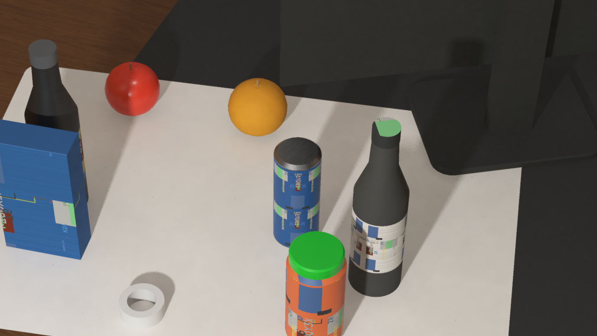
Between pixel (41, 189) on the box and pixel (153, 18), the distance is 1.41 metres.
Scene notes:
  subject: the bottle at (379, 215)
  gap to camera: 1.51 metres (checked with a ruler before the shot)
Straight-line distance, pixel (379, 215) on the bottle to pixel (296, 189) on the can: 0.12 metres.
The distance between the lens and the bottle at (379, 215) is 1.51 metres.
